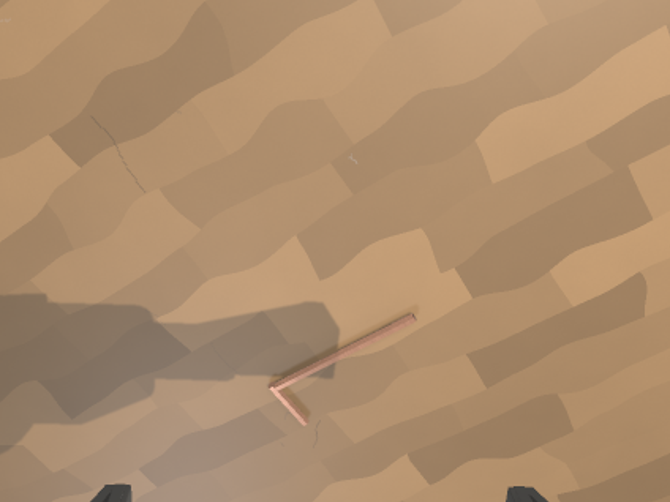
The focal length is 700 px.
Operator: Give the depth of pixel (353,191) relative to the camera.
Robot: 23.4cm.
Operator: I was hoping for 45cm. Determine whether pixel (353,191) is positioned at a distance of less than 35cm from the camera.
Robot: Yes.
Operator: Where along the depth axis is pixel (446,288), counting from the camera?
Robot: 25.4cm.
